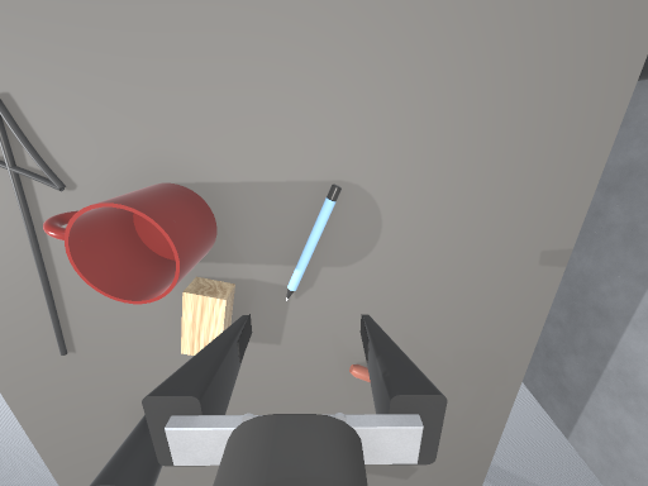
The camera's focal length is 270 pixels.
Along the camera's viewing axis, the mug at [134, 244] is 27.3 cm out.
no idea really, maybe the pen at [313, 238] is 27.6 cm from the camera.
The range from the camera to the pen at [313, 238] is 27.5 cm.
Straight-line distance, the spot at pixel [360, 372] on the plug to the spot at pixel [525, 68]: 34.8 cm.
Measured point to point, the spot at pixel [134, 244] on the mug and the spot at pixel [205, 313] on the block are 9.8 cm apart.
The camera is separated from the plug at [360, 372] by 34 cm.
